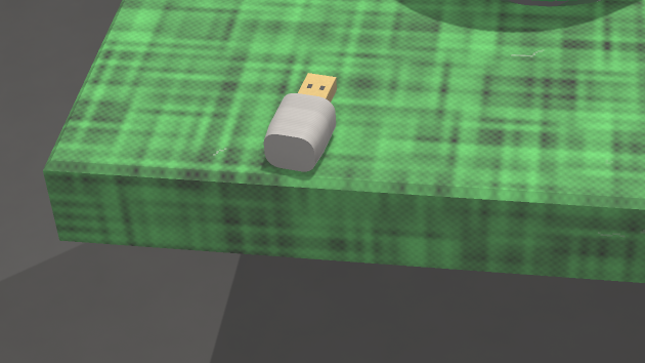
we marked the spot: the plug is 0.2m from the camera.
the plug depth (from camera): 0.2m
